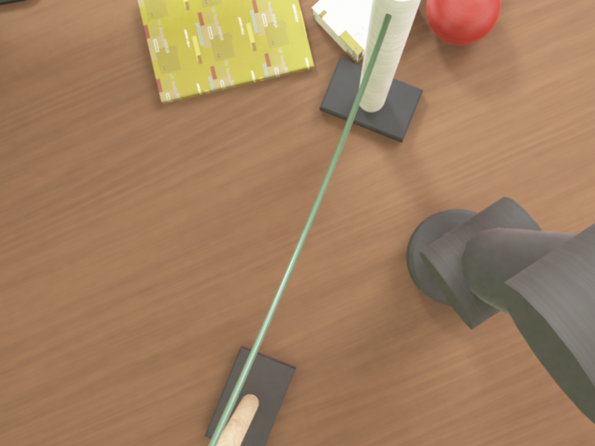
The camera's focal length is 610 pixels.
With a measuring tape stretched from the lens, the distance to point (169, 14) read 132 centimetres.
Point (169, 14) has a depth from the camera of 132 centimetres.
